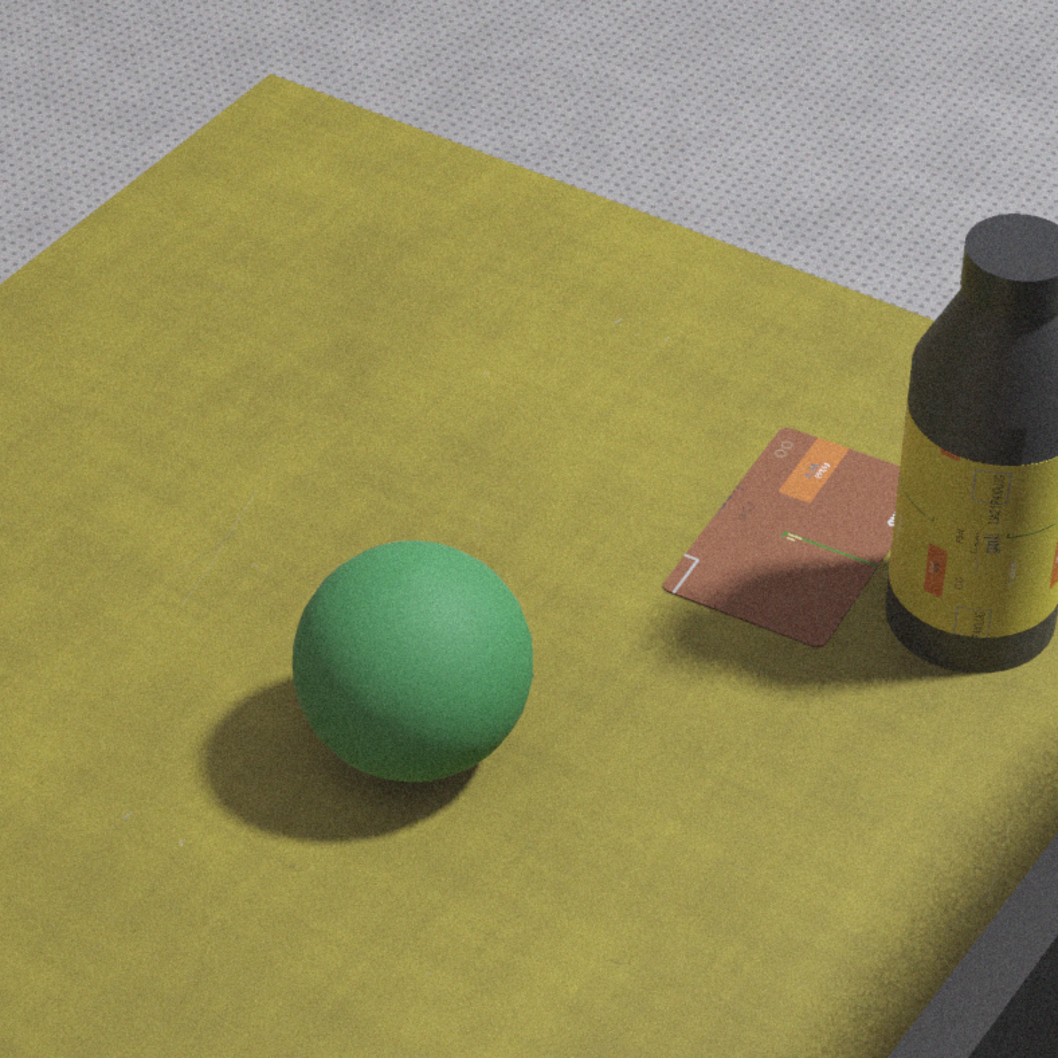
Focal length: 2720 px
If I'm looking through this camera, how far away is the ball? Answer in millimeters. It's 718 mm away.
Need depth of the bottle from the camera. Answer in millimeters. It's about 739 mm away.
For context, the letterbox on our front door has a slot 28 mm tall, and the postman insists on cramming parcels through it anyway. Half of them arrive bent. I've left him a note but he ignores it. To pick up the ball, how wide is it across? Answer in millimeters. Around 65 mm across.
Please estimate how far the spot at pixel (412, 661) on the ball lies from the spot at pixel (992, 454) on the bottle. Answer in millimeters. approx 167 mm
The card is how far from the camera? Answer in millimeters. The card sits about 837 mm away.
